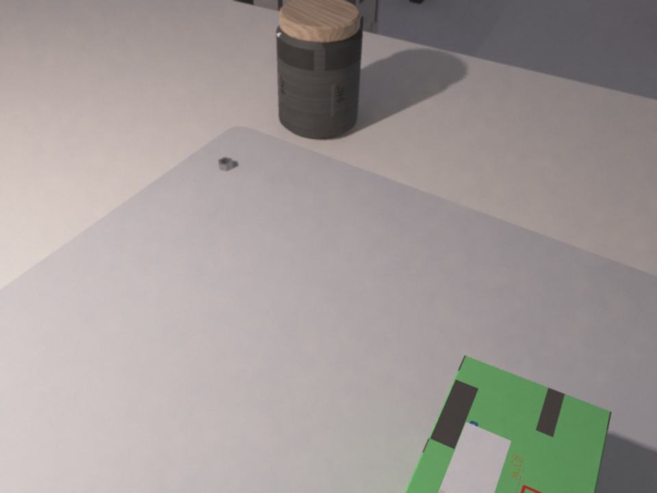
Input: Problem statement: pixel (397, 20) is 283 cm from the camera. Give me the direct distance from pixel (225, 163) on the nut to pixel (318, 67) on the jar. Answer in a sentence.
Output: Taking depth into account, pixel (225, 163) on the nut and pixel (318, 67) on the jar are 13 cm apart.
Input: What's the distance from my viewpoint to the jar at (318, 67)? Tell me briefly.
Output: The depth at the jar at (318, 67) is 60 cm.
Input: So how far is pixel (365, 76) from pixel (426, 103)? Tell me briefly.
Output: Pixel (365, 76) and pixel (426, 103) are 9 cm apart.
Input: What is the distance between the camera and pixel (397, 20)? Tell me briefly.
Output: Pixel (397, 20) sits 283 cm from the camera.
